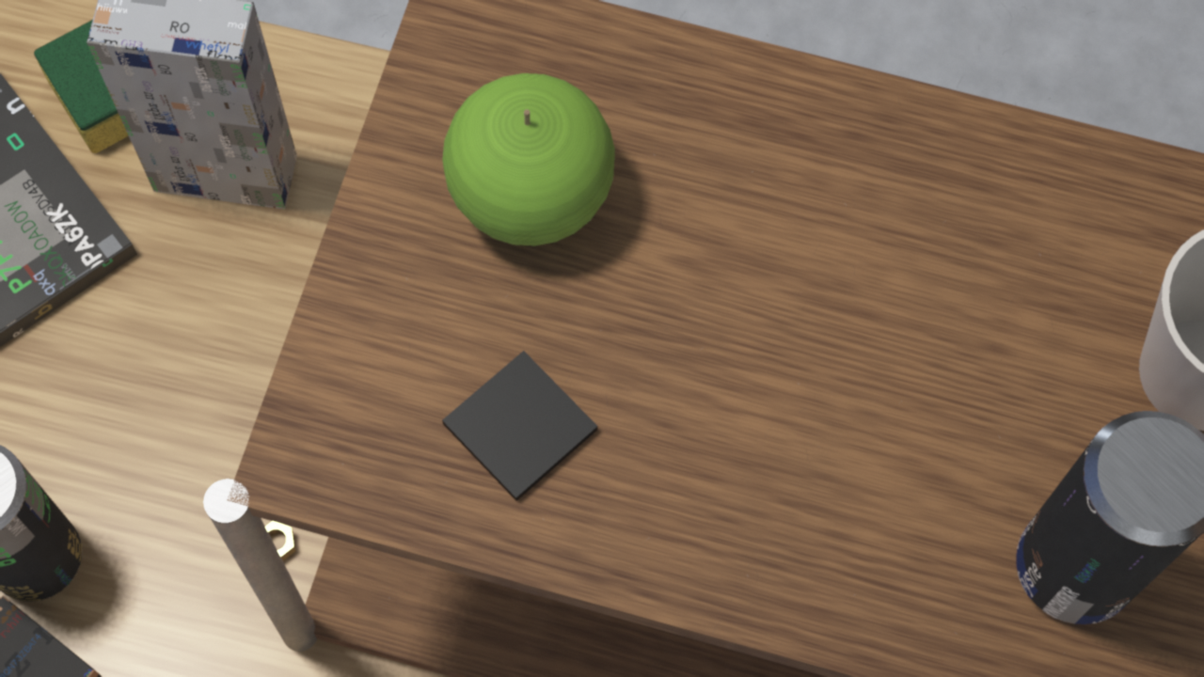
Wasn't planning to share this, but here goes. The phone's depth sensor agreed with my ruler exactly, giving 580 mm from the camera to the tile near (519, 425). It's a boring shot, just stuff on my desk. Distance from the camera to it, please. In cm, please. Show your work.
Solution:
Depth ≈ 58.0 cm, as given
There's nothing to calculate: the depth is 58.0 cm.
